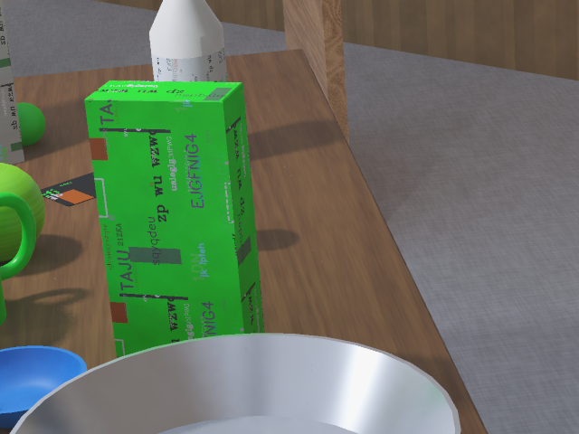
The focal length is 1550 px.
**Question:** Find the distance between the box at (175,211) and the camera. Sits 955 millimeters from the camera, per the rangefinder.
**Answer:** 955 millimeters

